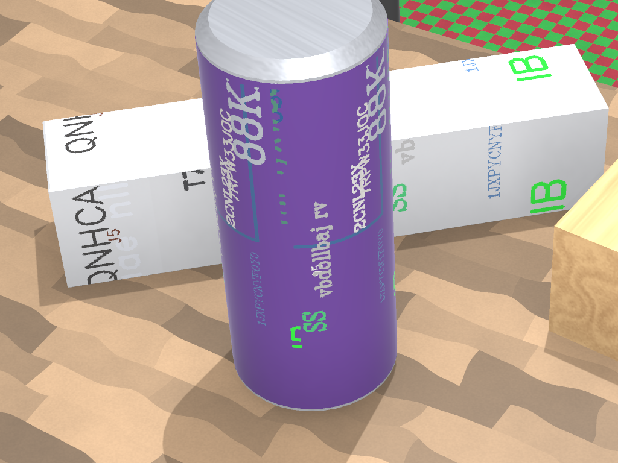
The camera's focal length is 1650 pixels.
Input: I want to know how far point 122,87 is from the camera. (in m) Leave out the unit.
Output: 0.659
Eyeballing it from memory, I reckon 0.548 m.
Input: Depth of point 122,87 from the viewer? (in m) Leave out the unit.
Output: 0.659
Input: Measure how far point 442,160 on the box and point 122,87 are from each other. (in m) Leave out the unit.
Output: 0.159
